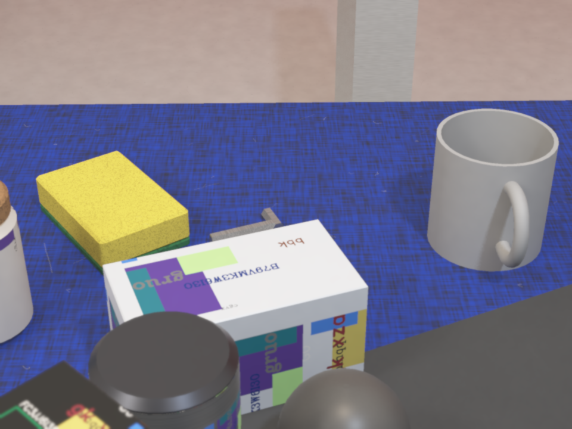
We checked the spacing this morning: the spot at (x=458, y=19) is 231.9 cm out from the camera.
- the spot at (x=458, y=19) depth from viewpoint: 231.9 cm
